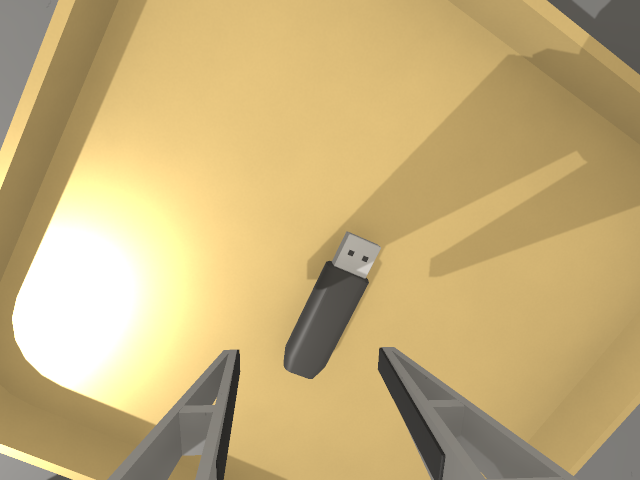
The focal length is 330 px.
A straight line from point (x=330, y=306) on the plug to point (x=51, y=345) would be 4 inches long.
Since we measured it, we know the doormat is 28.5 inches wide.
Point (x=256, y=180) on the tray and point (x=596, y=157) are 4.6 inches apart.
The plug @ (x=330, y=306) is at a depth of 4.4 inches.
